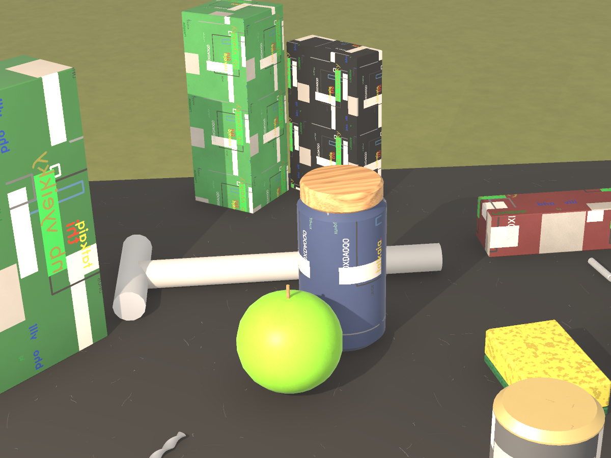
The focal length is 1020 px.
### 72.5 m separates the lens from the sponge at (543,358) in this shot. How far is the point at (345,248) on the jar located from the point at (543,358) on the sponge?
16.1 cm or so.

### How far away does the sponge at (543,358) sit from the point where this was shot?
Roughly 72.5 cm. The 72.5 m figure must have the wrong number or unit.

